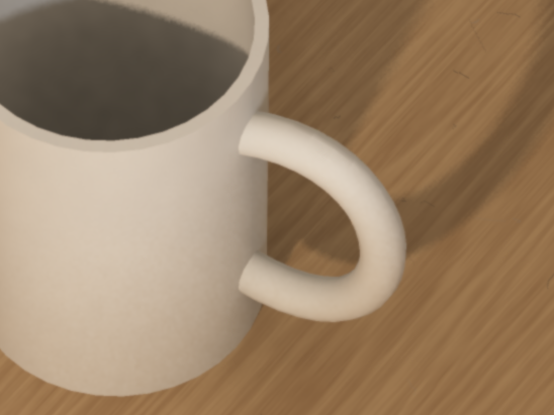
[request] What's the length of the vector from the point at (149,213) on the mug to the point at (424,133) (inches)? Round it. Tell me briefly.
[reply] Somewhere around 5 inches.
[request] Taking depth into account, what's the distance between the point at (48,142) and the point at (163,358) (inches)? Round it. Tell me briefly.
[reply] Estimated: 3 inches.
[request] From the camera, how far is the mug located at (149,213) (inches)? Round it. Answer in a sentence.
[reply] The mug located at (149,213) sits about 36 inches away.
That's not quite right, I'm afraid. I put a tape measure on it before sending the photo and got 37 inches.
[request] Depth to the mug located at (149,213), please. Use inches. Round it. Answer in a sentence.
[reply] The depth is 37 inches.
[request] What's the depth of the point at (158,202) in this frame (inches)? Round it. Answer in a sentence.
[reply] That's 37 inches.
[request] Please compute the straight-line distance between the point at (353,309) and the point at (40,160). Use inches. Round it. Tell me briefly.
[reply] Straight line: 3 inches.
